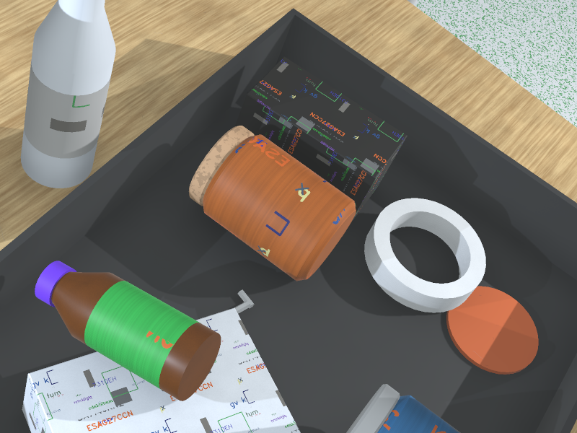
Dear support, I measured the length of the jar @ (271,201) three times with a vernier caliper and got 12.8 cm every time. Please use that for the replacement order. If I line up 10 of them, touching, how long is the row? 128 cm.
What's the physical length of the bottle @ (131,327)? Approximately 13.5 cm.
